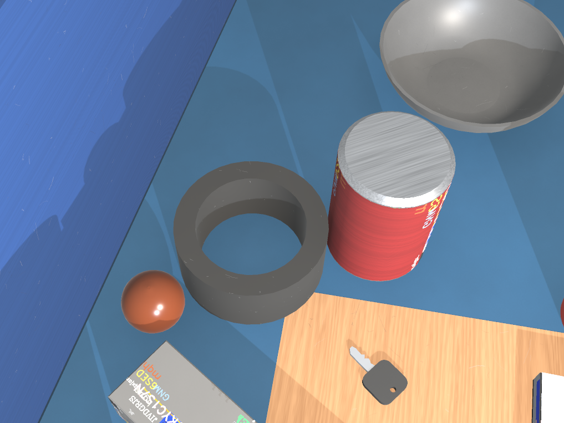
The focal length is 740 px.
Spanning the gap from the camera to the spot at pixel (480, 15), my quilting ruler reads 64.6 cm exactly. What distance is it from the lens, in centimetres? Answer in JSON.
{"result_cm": 64.6}
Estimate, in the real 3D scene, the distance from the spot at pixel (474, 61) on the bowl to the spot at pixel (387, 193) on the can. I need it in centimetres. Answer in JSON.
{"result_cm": 25.5}
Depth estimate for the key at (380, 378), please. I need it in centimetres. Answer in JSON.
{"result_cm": 49.6}
